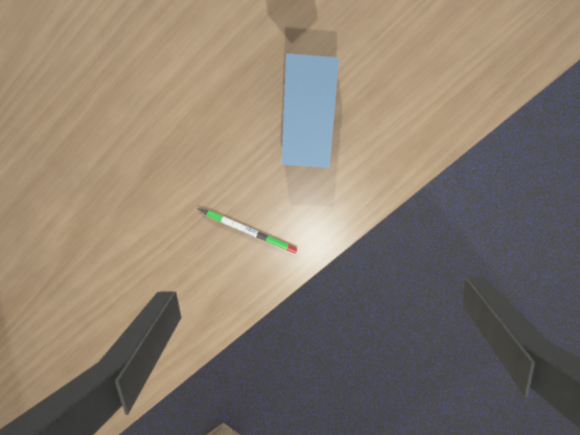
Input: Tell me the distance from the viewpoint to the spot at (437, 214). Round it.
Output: 1.35m.
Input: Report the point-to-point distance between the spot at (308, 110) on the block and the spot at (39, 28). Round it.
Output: 0.31m.
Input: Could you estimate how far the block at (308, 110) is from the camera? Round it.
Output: 0.37m.
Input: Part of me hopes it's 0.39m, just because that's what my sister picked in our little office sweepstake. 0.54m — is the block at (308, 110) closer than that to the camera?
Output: Yep.
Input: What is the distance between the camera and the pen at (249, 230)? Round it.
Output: 0.46m.
